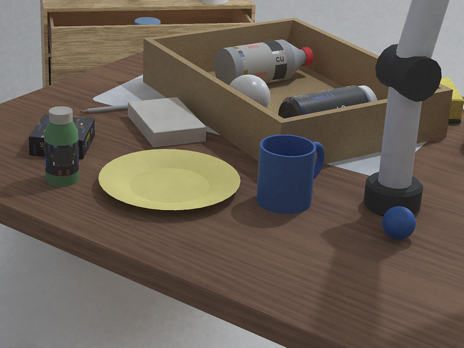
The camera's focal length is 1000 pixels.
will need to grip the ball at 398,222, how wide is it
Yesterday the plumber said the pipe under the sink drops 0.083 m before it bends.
0.039 m.
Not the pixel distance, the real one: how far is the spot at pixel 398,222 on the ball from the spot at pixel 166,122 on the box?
0.408 m.
